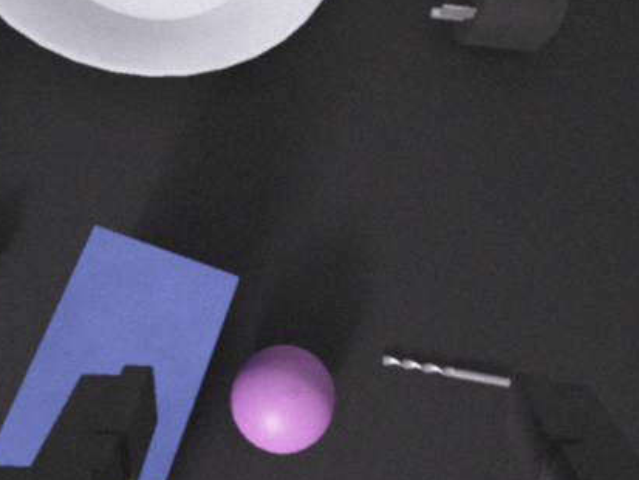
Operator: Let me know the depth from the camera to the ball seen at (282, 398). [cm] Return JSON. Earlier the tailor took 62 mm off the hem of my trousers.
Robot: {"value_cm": 22.1}
